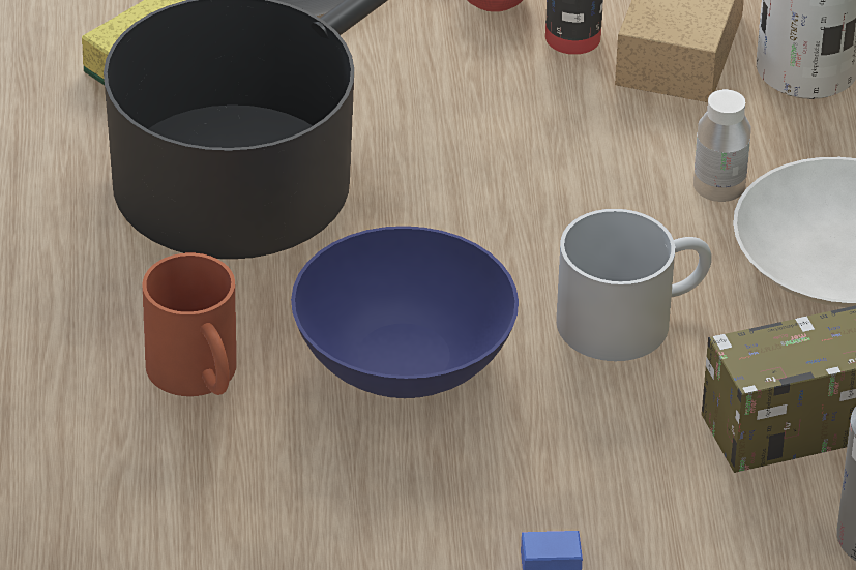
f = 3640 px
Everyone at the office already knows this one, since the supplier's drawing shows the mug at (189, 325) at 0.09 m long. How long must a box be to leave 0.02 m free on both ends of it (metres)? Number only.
0.13

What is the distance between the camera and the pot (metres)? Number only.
2.54

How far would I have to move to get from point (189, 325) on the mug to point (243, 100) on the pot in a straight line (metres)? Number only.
0.3

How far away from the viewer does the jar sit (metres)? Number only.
2.51

